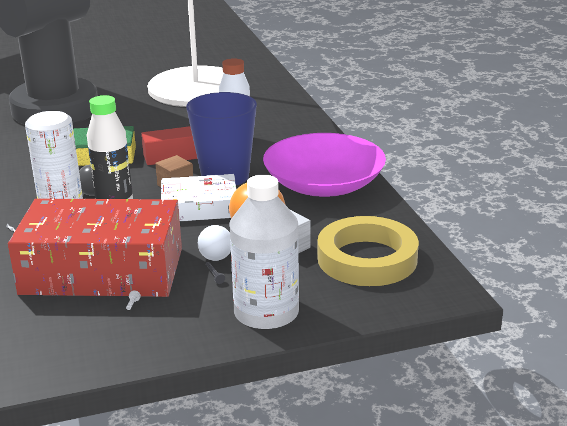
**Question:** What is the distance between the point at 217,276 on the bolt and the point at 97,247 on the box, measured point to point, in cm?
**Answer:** 13.2

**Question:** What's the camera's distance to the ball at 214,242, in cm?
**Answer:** 99.8

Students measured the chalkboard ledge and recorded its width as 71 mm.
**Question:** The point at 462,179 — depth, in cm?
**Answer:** 270.9

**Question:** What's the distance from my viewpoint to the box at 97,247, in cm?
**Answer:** 93.5

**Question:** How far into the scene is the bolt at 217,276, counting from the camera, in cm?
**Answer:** 97.5

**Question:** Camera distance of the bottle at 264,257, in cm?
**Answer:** 86.8

